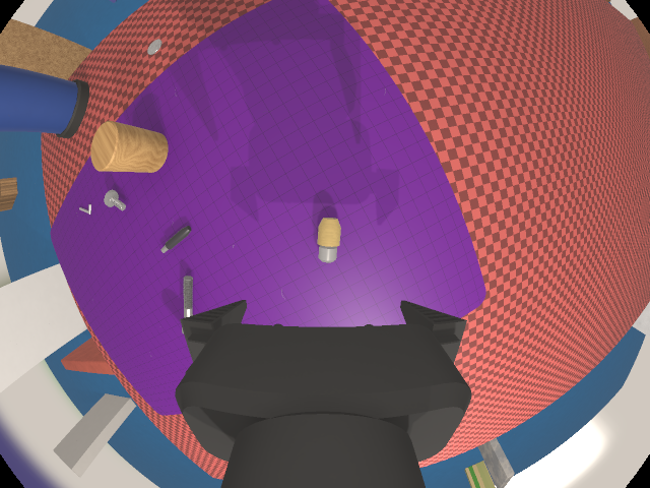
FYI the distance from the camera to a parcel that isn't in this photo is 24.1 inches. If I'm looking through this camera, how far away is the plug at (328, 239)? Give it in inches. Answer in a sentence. It's about 7.2 inches away.
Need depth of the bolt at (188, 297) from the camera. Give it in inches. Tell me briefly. Estimated at 8.2 inches.
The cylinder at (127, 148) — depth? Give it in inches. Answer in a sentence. I'd estimate 5.3 inches.
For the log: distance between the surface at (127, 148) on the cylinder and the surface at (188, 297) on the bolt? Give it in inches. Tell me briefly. Roughly 5.9 inches in a straight line.
